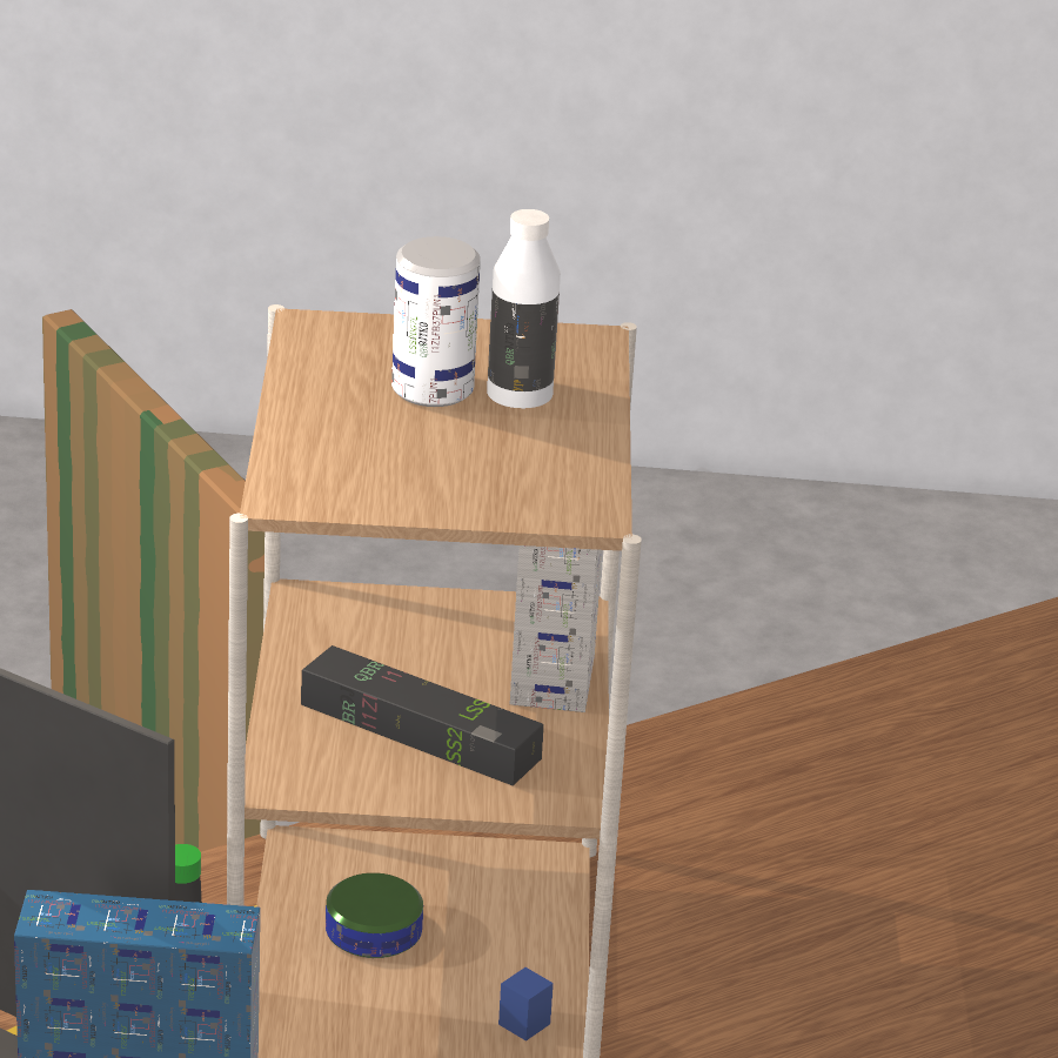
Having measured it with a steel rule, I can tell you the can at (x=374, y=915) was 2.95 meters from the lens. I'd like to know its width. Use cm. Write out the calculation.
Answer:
Distance = 295.0 cm (from the question)
Edges: (326, 915), (422, 915)
Size in the image = 422 − 326 = 96 px
Focal length ≈ 3400 px
Real size = distance × size in the image / focal length = 295.0 × 96 / 3400 = 8.3 cm
